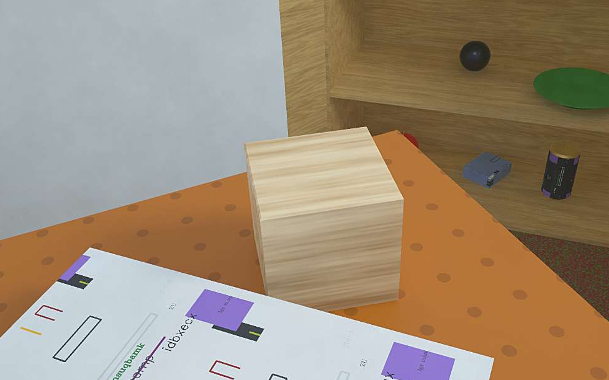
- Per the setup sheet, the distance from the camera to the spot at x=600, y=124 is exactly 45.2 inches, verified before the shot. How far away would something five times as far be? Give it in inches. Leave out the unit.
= 226
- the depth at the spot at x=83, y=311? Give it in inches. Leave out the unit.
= 9.9
